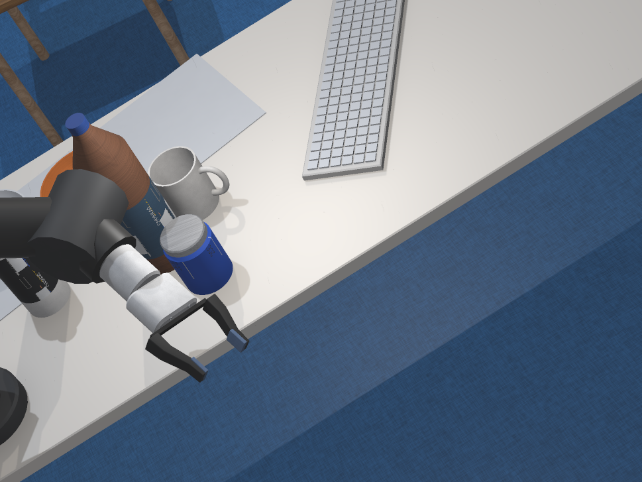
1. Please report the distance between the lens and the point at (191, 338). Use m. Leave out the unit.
1.98
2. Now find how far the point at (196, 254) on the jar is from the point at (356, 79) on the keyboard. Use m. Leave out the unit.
0.43
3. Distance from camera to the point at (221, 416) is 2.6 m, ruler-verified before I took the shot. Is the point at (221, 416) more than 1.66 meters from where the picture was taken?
Yes.
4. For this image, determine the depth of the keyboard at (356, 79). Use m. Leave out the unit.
2.13
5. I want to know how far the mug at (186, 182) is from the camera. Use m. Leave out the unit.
2.02
